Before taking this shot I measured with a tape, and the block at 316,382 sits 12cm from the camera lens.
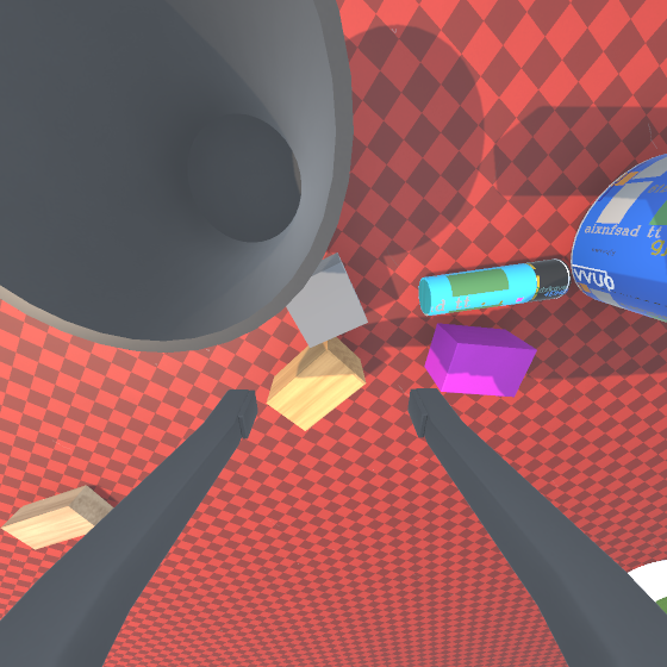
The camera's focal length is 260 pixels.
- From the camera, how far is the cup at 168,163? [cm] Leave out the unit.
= 9.2
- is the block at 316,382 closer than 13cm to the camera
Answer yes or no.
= yes
